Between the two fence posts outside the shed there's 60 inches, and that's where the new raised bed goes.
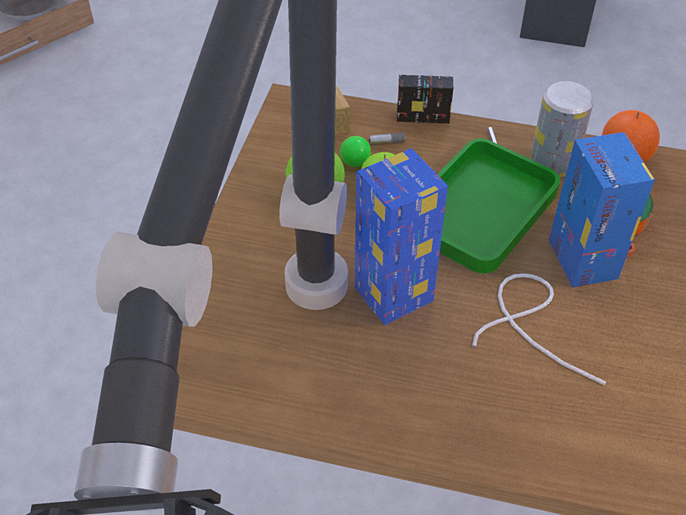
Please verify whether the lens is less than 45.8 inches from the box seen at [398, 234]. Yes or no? yes
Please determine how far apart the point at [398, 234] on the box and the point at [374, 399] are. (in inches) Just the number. 7.6
